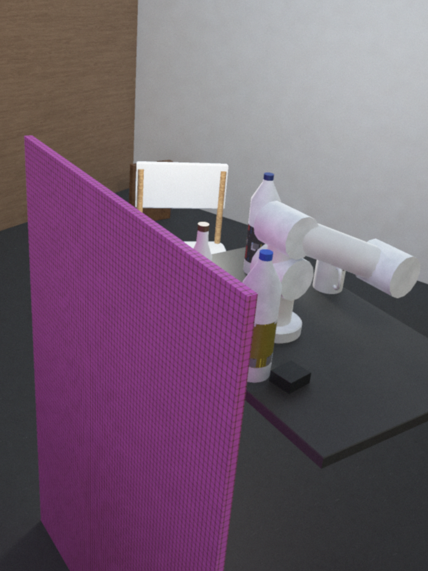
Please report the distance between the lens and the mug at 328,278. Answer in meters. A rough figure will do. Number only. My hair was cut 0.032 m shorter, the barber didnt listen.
2
